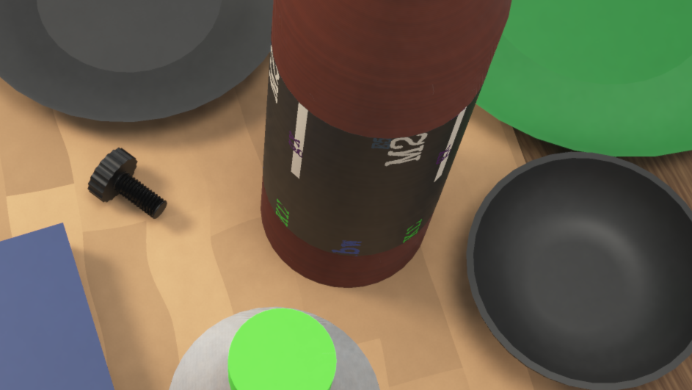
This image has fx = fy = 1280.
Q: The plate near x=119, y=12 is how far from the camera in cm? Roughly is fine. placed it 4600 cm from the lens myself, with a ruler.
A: It looks closer to 60 cm, so I'd double-check that 4600 cm.
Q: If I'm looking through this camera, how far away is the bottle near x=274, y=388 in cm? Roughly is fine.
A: Roughly 35 cm.
